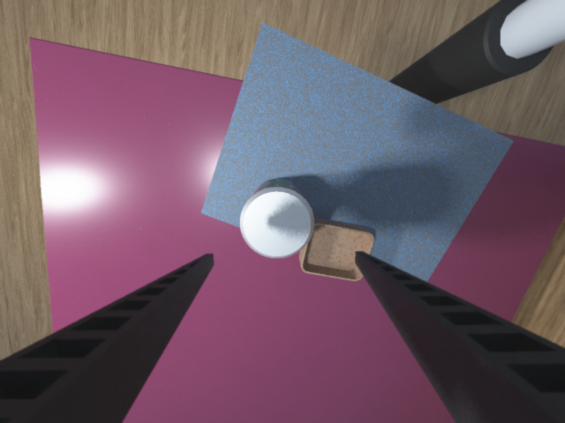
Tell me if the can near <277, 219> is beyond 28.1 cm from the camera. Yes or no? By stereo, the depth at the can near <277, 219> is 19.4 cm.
no

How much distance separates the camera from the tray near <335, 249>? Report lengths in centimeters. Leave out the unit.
30.9

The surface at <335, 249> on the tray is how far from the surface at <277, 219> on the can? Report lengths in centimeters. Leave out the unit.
14.8

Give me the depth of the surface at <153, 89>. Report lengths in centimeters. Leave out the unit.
26.1

